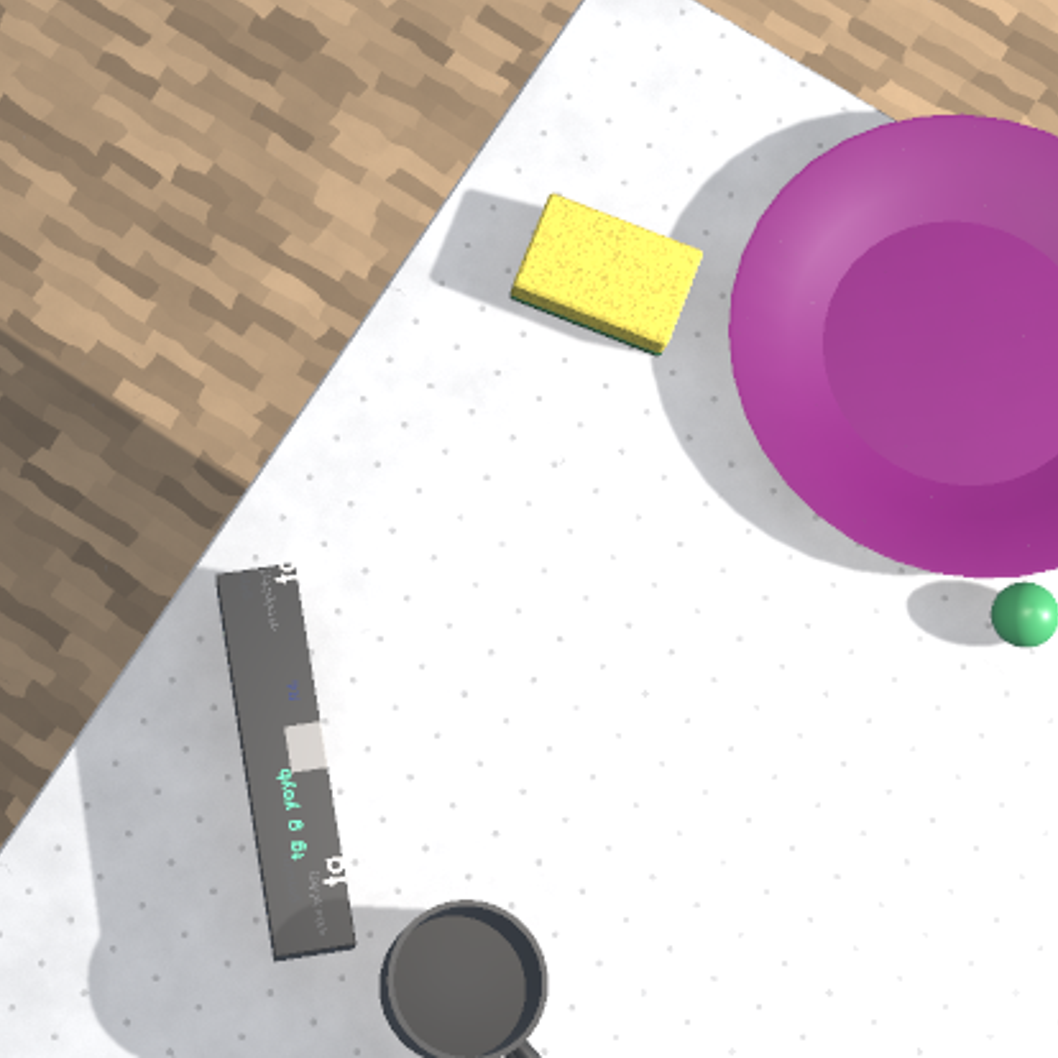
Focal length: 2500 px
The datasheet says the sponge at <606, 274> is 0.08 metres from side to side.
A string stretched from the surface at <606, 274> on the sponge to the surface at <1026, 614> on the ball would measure 0.37 metres.
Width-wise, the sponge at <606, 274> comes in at 0.08 metres.
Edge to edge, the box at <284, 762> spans 0.05 metres.
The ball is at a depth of 1.69 metres.
